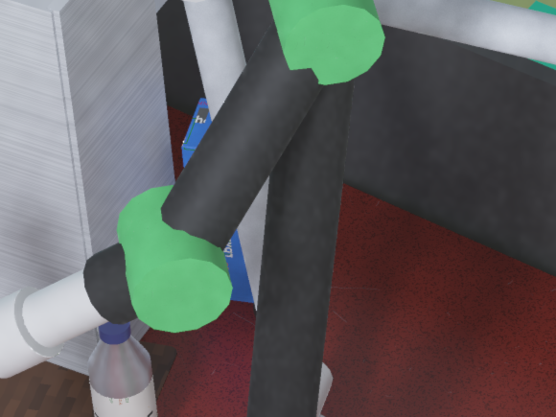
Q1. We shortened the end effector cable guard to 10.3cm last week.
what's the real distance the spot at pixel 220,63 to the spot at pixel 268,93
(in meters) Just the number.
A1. 0.28

